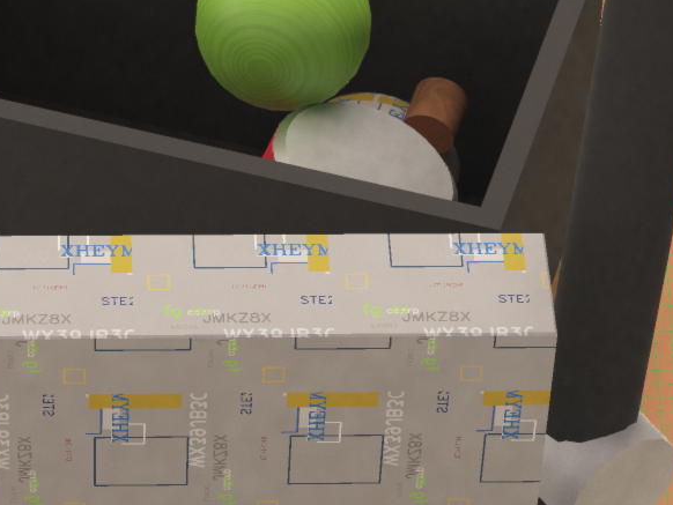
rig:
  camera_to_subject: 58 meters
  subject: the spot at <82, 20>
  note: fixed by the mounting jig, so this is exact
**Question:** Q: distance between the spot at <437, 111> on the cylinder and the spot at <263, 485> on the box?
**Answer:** Approximately 0.33 meters.

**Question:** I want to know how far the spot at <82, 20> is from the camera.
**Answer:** 58 meters can't be right. It looks like about 1.84 meters.

